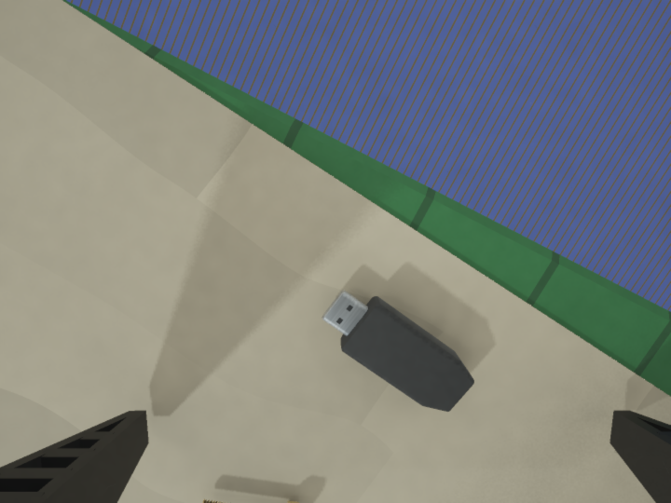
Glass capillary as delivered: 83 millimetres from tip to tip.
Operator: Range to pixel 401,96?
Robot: 826 millimetres.
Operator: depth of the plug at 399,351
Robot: 99 millimetres.
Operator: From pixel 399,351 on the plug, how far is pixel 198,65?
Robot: 837 millimetres.
